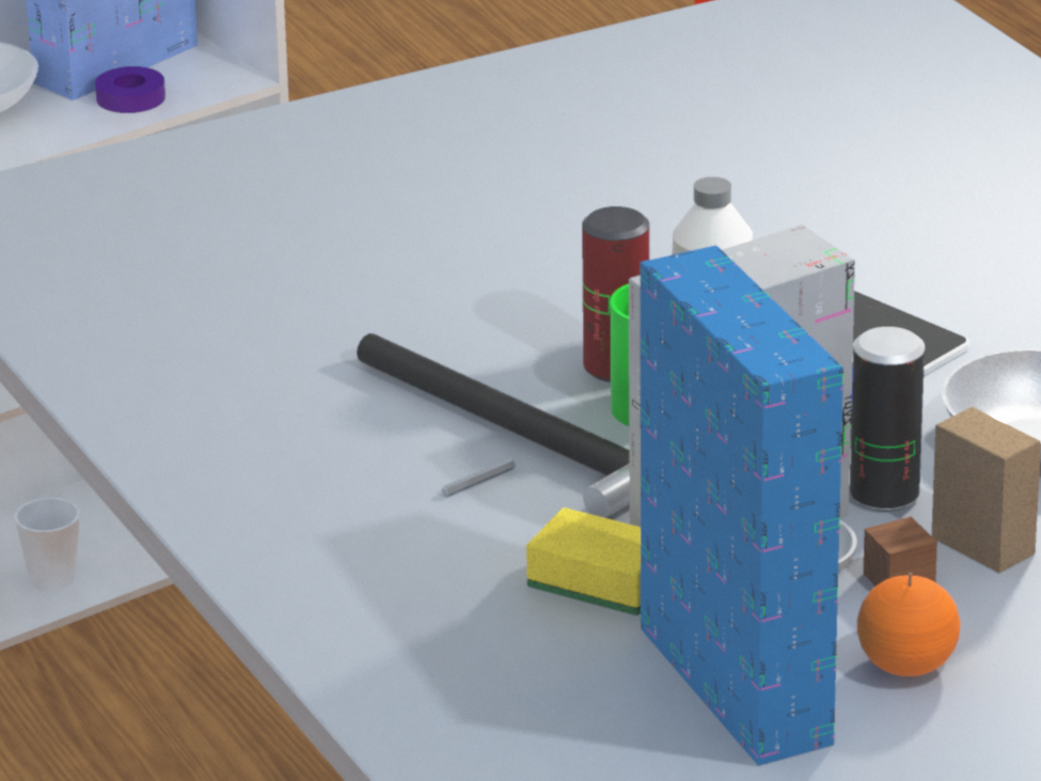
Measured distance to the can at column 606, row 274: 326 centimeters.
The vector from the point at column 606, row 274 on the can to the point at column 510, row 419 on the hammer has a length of 14 centimeters.
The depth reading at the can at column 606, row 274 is 326 centimeters.
